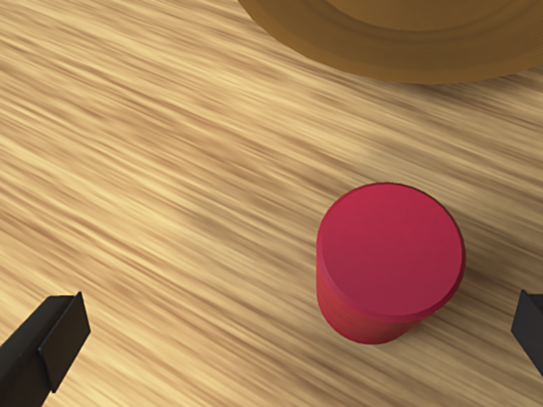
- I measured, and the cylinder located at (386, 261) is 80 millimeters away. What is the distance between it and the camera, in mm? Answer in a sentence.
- It's 80 millimeters away.
